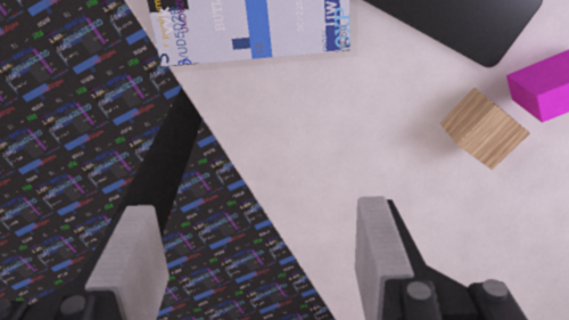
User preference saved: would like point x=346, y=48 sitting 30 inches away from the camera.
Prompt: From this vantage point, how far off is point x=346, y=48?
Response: 15.6 inches

